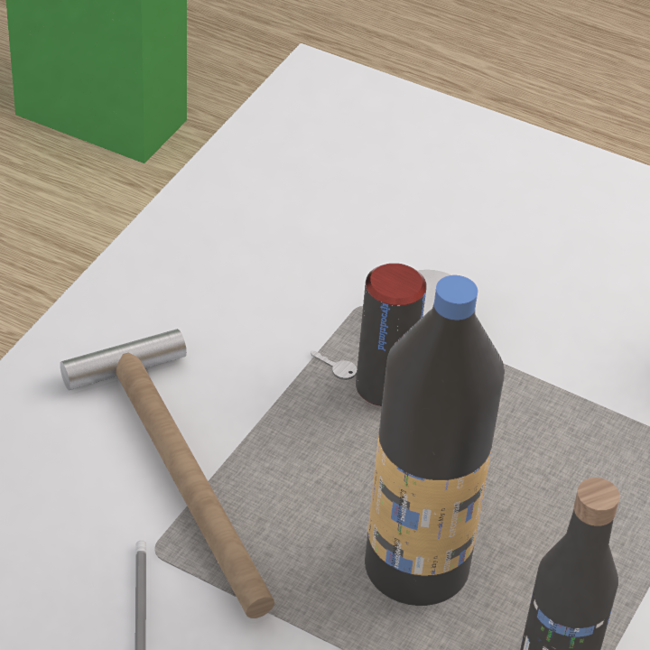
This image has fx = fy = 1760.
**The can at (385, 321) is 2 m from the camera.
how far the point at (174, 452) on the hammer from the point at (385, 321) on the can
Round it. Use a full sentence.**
The direct distance between the point at (174, 452) on the hammer and the point at (385, 321) on the can works out to 0.3 m.

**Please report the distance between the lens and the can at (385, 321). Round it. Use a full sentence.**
Along the camera's viewing axis, the can at (385, 321) is 2 m out.

